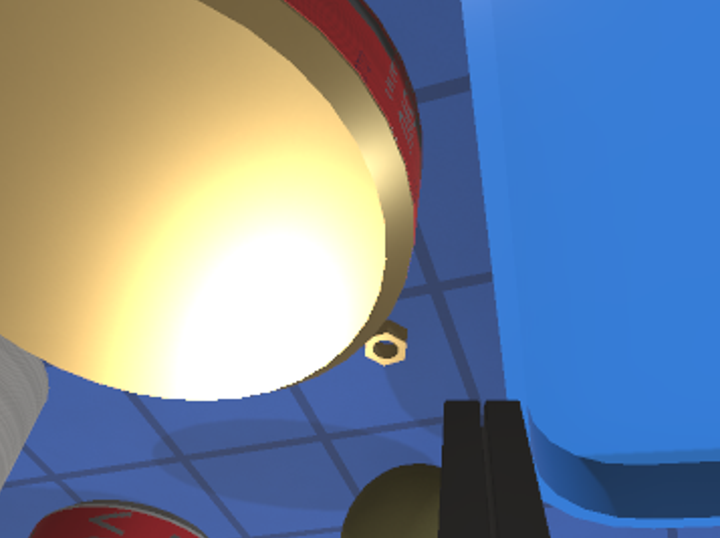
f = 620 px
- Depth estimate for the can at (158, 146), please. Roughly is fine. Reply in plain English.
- About 9 cm.
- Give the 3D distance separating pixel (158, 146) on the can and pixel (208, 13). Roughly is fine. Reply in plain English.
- Estimated: 2 cm.
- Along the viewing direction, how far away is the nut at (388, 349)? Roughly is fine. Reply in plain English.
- Maybe 16 cm.
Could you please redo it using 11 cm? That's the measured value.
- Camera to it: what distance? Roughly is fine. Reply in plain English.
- You said it's 11 cm.
